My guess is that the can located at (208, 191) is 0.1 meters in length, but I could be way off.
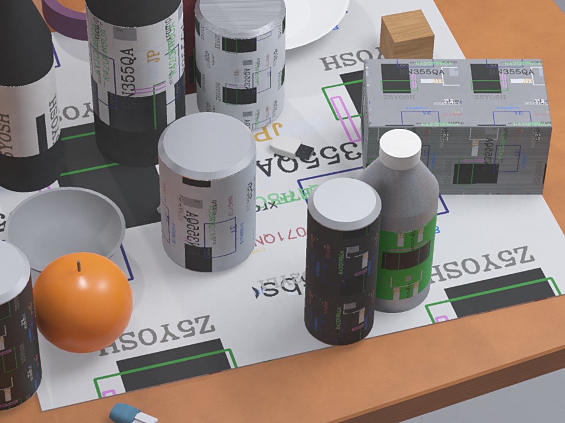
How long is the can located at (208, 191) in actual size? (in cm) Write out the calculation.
Depth ≈ 155.9 cm
Opposite edges: (206, 112), (206, 272)
Size in the image = 272 - 112 = 160 px
Focal length ≈ 2020 px
Real size = depth × size in the image / focal length = 155.9 × 160 / 2020 = 12.3 cm
